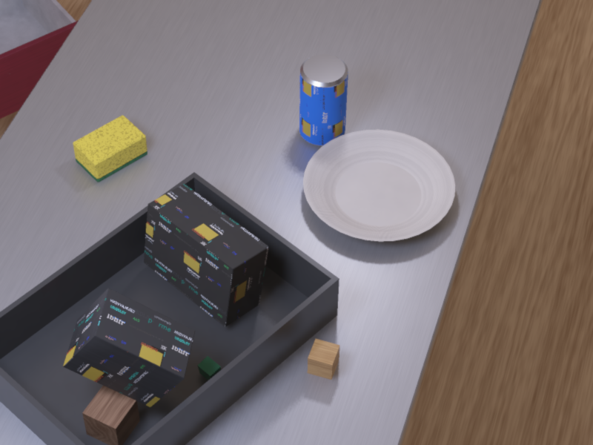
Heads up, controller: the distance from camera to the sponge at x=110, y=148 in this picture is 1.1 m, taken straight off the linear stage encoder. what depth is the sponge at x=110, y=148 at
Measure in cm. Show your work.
Distance ~ 110.0 cm (as stated)
So the depth is 110.0 cm.
